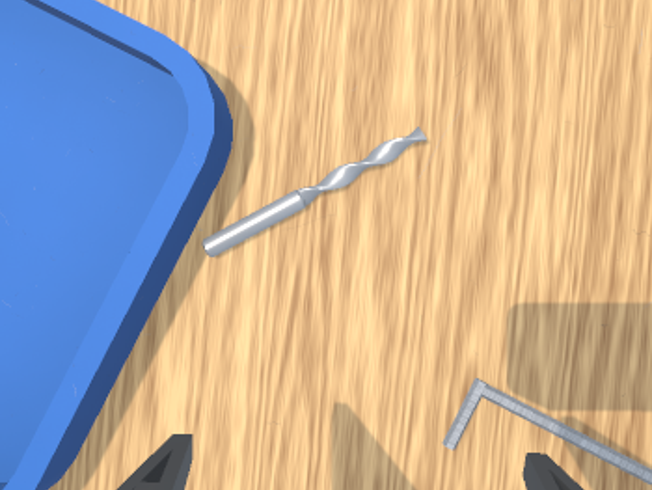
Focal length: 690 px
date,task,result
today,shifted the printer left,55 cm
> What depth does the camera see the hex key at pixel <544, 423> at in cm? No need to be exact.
22 cm
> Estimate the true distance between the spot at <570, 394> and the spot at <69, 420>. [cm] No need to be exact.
16 cm
